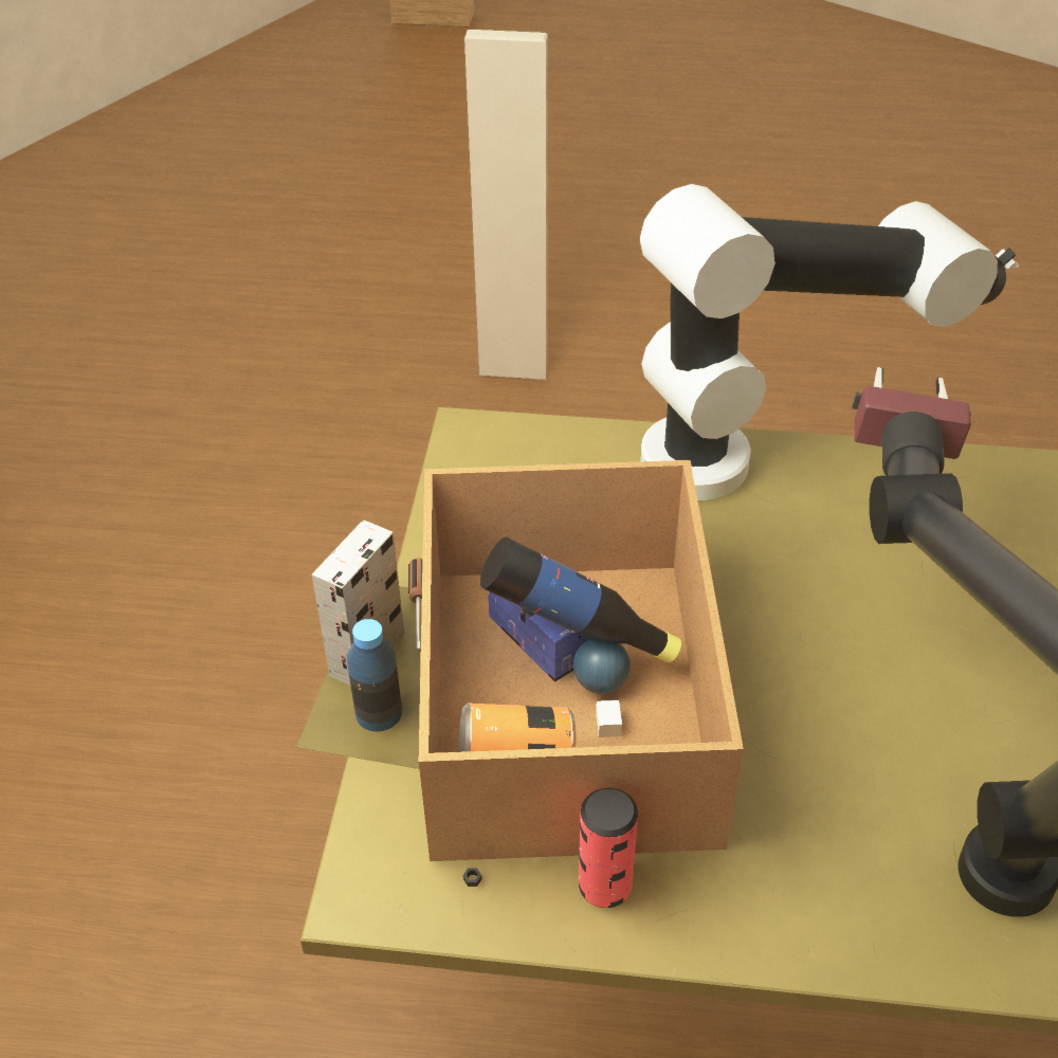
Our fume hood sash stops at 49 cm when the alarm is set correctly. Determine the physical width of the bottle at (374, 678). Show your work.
Depth ≈ 145.0 cm
Endpoints: (349, 678), (397, 672)
Span in pixels = √((397 − 349)² + (678 − 672)²) = 48 px
Focal length ≈ 1380 px
Real span = depth × span in pixels / focal length = 145.0 × 48 / 1380 = 5.0 cm
